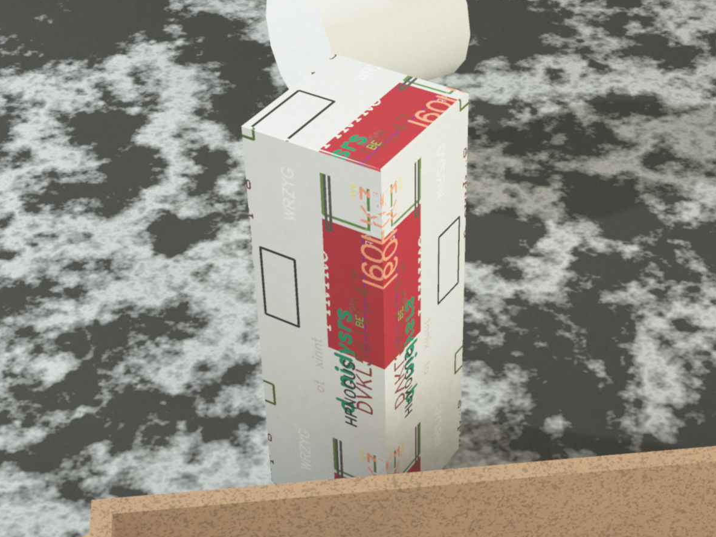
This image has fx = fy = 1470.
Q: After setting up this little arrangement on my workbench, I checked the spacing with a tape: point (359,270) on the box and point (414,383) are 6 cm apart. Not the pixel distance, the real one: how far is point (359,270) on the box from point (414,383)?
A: 6 cm
